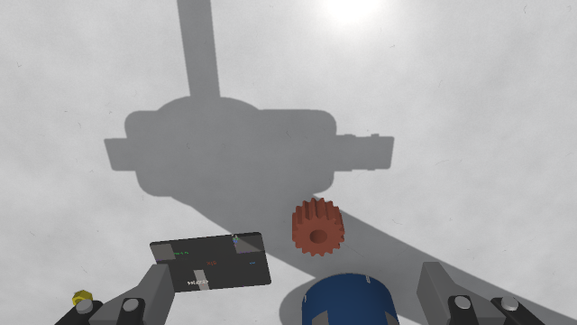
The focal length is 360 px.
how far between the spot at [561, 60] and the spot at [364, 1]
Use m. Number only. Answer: 0.119
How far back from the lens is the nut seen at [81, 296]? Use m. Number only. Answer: 0.293
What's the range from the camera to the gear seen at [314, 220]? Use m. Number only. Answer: 0.236
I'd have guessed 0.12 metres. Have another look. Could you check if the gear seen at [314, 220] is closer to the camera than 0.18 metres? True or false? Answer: False
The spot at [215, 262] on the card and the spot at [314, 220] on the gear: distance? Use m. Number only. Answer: 0.095
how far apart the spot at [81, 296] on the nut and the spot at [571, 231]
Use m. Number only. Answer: 0.38
